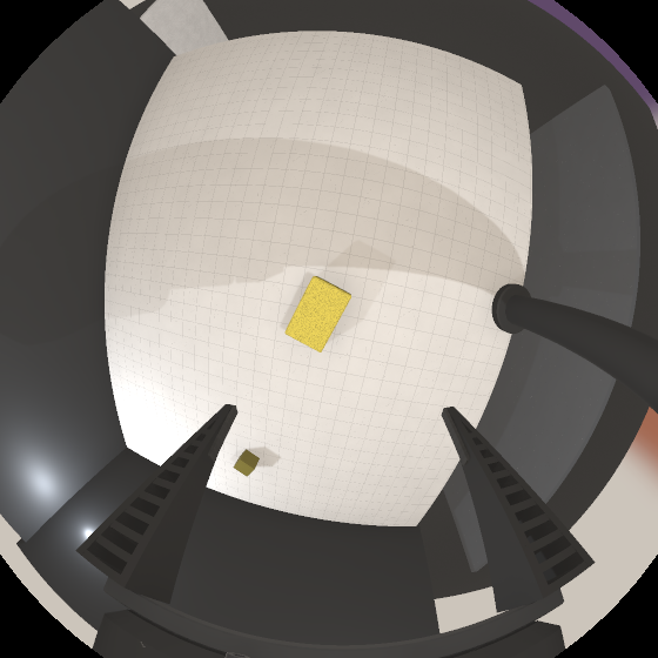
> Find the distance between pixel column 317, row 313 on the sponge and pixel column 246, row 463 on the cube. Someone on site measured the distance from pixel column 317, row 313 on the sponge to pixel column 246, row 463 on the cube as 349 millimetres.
349 millimetres
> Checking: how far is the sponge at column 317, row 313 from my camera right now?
approximately 364 millimetres
